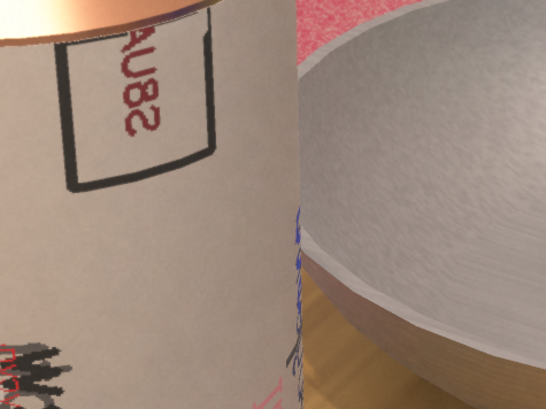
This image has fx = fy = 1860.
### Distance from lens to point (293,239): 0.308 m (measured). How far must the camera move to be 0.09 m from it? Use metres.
That comes to 0.218 m.

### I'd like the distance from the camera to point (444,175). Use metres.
Depth: 0.498 m.

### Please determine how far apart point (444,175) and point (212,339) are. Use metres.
Straight line: 0.215 m.

